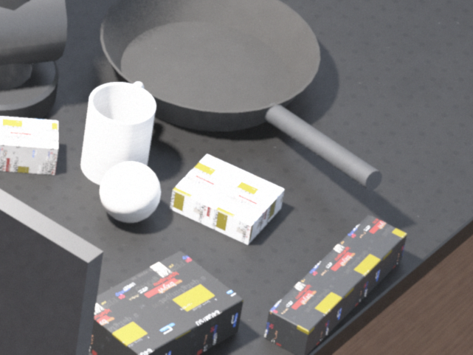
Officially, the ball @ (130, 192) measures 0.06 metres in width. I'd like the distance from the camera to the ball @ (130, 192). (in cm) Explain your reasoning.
Real span ≈ 6.0 cm (given)
Edge pixels: (103, 205), (156, 178)
Apparent span = √((156 - 103)² + (205 - 178)²) = 59 px
Focal length ≈ 3110 px
Depth = focal length · real span / apparent span = 3110 · 6.0 / 59 = 316.3 cm
